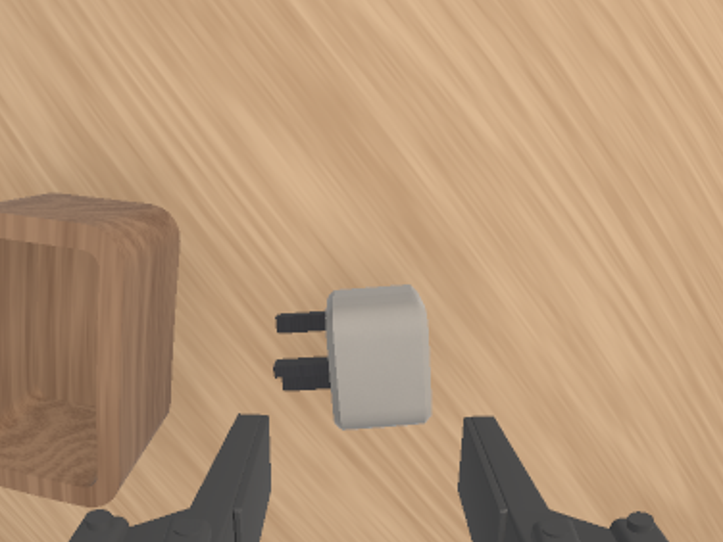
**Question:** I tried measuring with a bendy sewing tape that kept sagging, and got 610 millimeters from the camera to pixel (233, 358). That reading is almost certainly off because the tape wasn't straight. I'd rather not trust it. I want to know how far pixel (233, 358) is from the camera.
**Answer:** approx. 246 millimeters

